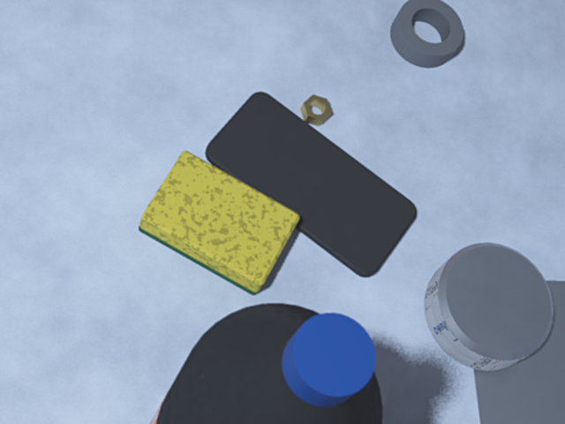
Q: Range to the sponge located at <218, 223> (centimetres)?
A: 67.4 centimetres.
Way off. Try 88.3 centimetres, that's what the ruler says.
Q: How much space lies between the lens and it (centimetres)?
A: 88.3 centimetres.
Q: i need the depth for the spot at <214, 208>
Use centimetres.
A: 88.8 centimetres.
